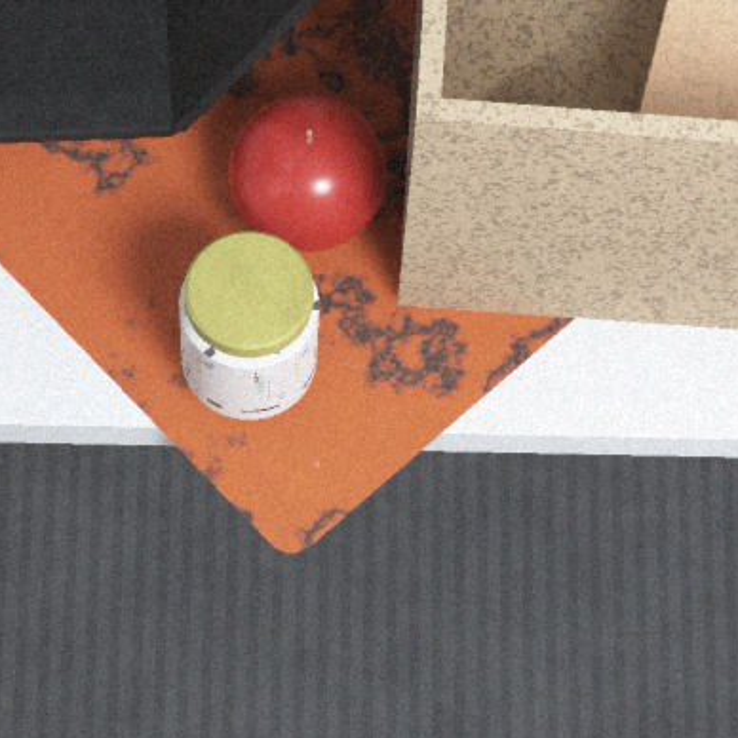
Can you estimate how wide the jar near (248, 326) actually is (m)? Approx. 0.07 m.
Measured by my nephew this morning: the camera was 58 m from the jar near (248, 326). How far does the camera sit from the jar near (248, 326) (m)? That 58 m doesn't fit this picture. I'd estimate 1.75 m.
